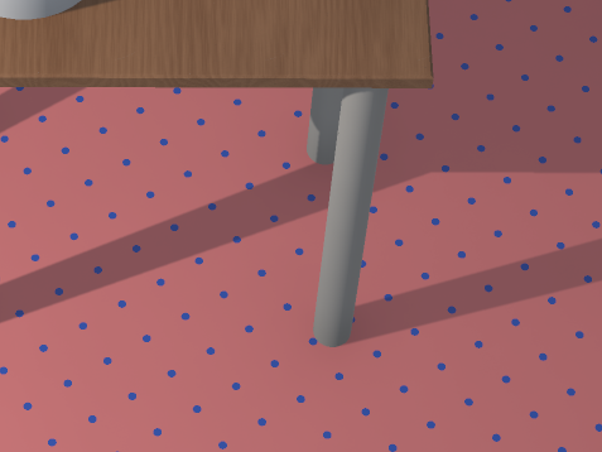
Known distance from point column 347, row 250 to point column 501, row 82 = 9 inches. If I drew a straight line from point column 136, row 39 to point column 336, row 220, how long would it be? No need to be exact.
Roughly 7 inches
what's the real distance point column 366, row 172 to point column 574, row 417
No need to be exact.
Roughly 9 inches
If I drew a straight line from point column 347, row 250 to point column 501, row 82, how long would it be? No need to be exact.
9 inches
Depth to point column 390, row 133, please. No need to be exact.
Roughly 56 inches
